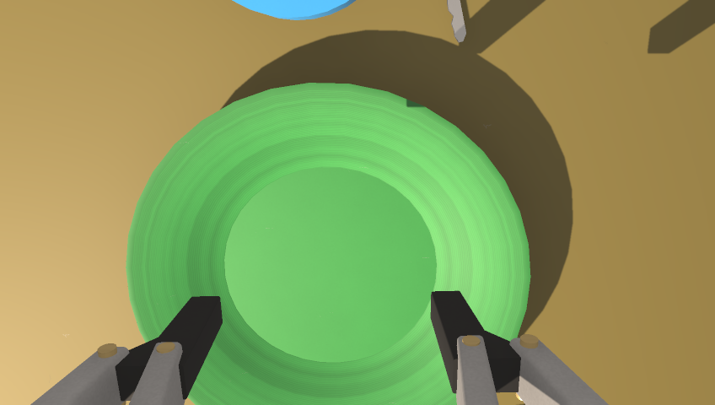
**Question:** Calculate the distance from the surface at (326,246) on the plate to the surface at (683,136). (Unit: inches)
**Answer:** 7.1 inches.

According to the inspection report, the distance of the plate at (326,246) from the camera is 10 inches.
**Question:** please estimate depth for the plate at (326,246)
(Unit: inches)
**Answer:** 10 inches.

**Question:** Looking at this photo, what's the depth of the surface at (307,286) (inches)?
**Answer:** 10.2 inches.

